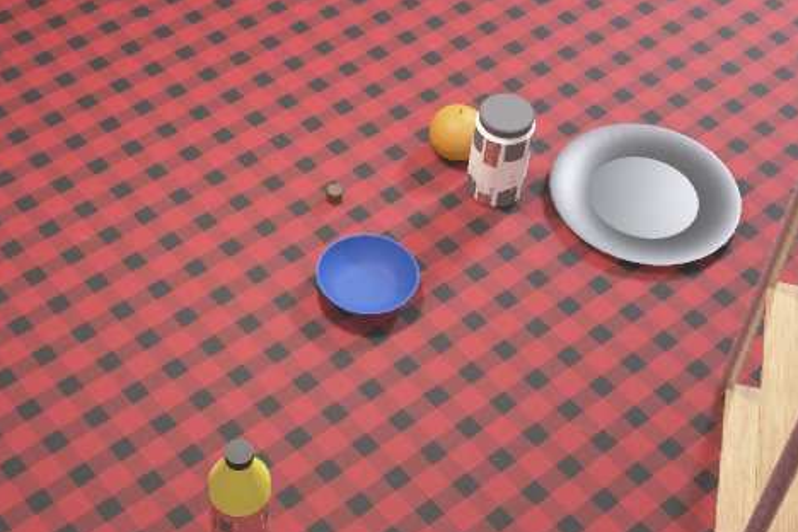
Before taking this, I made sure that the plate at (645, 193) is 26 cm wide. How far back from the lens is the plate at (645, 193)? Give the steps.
True size ~ 26.0 cm (from the question)
Edges: (550, 170), (739, 217)
Size in pixels = sqrt((739 - 550)**2 + (217 - 170)**2) = 195 px
Focal length ~ 1510 px
Distance = focal length * true size / size in pixels = 1510 * 26.0 / 195 = 201.3 cm
